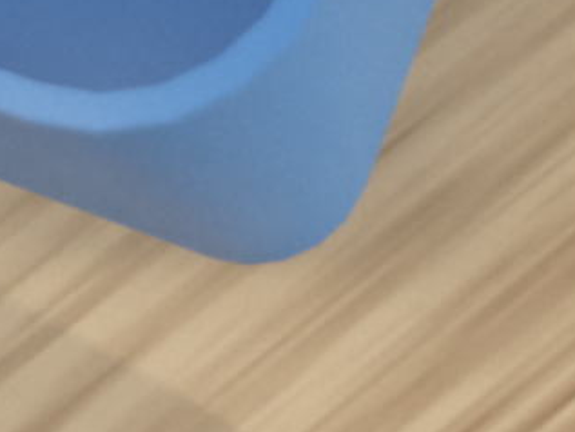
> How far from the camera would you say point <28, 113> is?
0.082m.
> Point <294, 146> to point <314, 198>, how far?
0.027m.
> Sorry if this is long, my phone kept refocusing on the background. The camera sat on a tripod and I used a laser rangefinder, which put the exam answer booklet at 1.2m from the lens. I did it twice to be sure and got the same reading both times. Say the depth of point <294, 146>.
0.104m.
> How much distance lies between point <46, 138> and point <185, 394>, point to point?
0.078m.
